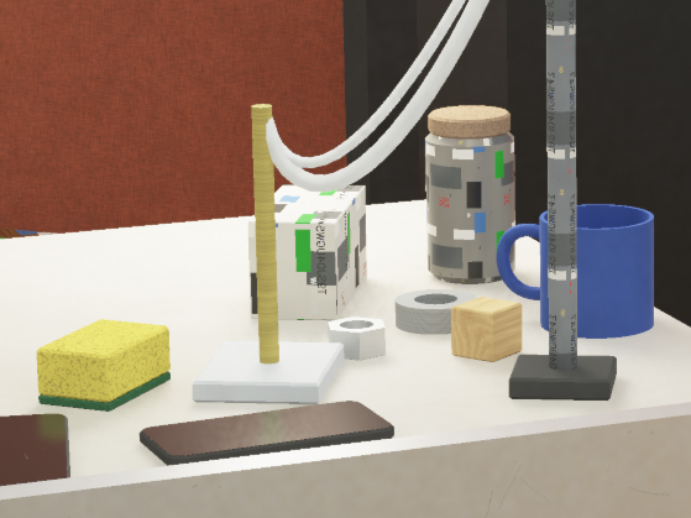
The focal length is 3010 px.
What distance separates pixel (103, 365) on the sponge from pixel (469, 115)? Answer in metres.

0.44 m.

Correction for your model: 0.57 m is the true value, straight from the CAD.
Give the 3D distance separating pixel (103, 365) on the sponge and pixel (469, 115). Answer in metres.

0.57 m.

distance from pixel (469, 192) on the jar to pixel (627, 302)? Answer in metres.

0.26 m.

